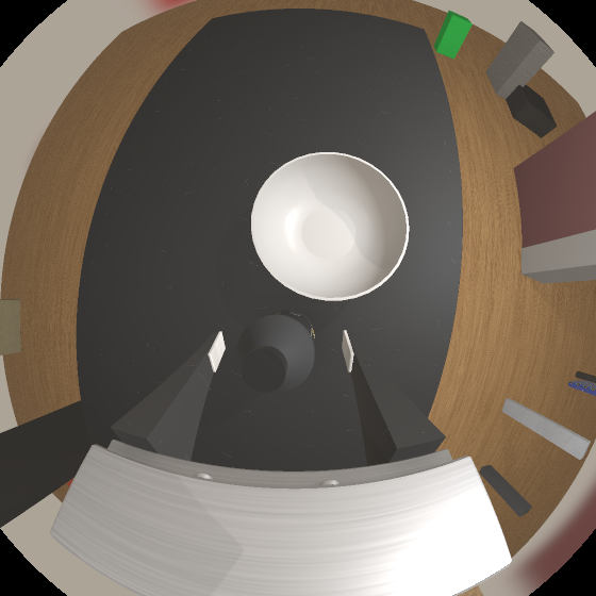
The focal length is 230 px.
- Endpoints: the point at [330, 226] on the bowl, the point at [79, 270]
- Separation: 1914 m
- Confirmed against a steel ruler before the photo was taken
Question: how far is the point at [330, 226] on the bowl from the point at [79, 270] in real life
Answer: 1914 m can't be right. It looks like about 1914 mm.

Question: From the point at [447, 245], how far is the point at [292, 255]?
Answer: roughly 223 mm

